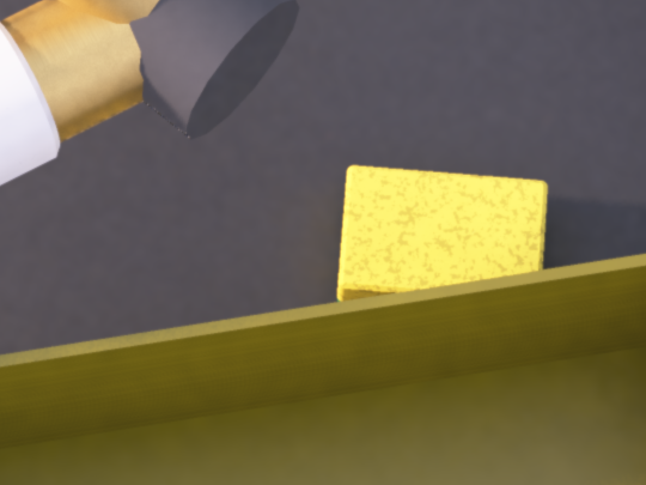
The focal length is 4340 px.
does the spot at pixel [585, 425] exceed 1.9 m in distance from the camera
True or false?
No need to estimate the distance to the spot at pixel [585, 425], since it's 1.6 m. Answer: false
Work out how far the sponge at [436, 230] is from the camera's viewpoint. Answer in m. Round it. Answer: 1.6 m
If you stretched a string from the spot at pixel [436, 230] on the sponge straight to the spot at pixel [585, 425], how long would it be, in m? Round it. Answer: 0.1 m
